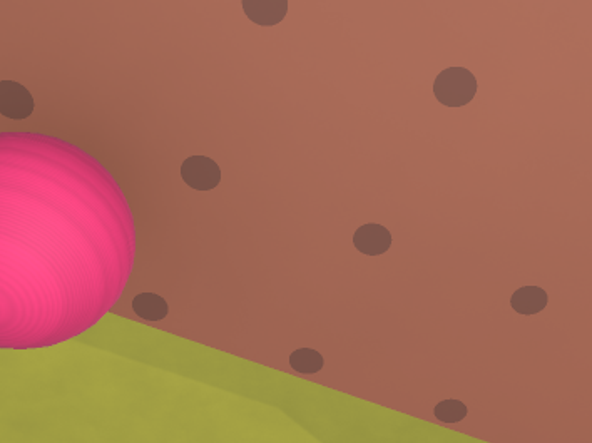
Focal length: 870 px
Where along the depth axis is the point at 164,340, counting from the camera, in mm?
1256
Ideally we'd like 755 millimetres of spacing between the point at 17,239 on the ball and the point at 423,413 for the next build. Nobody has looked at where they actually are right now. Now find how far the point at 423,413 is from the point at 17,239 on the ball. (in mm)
115
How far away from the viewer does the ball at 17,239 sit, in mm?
157
